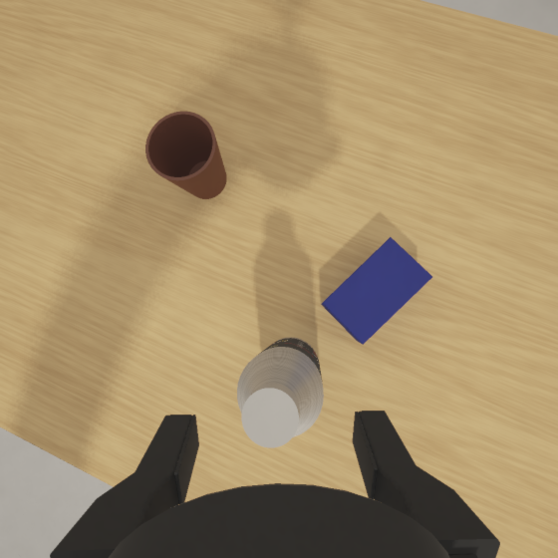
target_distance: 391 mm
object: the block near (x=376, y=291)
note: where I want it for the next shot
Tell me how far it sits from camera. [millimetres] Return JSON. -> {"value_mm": 294}
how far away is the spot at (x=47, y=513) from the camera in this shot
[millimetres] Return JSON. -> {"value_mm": 1251}
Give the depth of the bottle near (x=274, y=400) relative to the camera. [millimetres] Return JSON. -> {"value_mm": 169}
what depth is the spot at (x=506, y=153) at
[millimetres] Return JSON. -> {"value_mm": 338}
